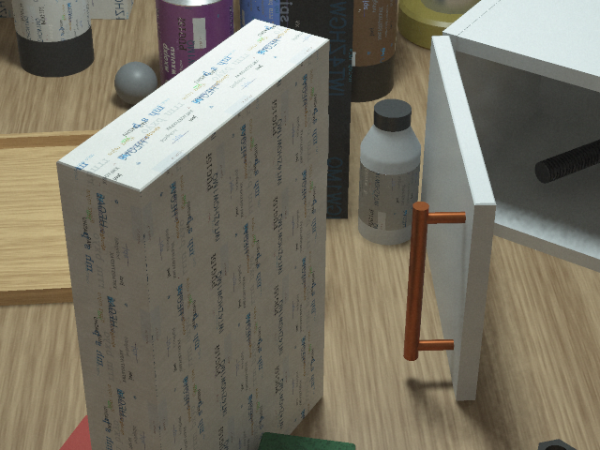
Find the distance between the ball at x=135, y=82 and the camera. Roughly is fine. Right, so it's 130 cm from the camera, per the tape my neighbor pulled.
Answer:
130 cm
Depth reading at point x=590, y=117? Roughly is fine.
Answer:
126 cm
